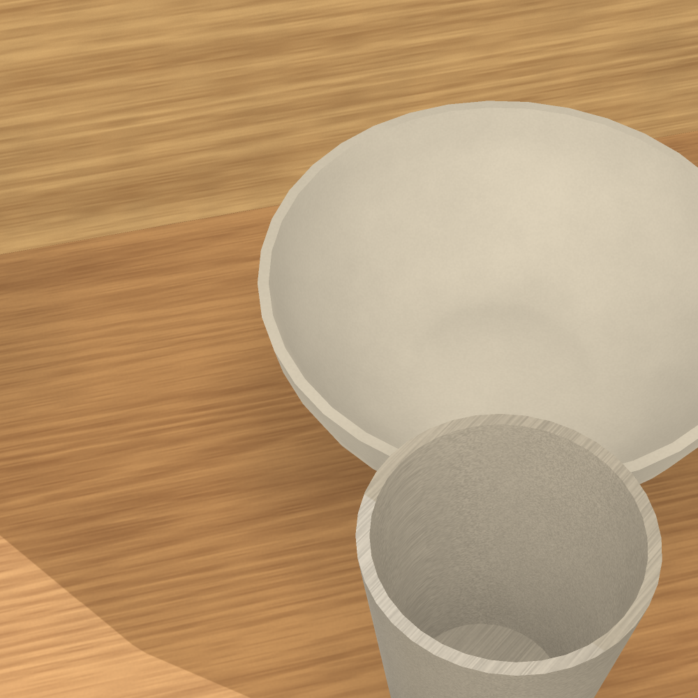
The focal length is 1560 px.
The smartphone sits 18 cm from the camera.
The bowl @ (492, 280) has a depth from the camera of 48 cm.
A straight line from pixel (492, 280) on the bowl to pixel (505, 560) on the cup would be 12 cm long.
